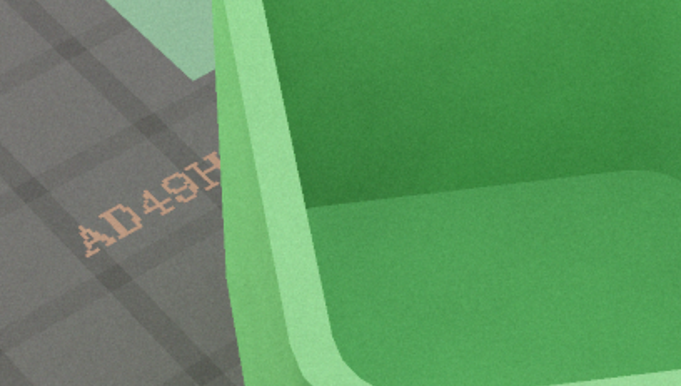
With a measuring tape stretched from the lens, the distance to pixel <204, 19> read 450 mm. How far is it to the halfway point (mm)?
225 mm

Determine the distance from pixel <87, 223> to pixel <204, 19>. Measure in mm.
57 mm

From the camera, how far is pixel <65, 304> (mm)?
400 mm

